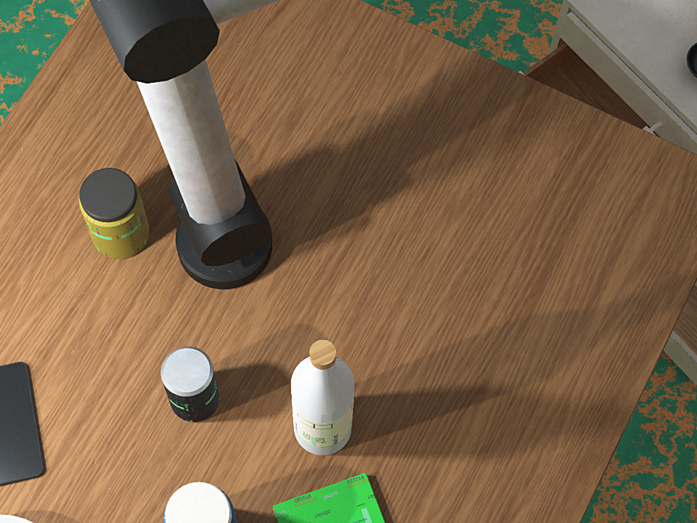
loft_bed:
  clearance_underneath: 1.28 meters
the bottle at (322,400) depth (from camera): 1.65 meters.
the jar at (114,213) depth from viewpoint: 1.82 meters.
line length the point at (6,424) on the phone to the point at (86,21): 0.63 meters.
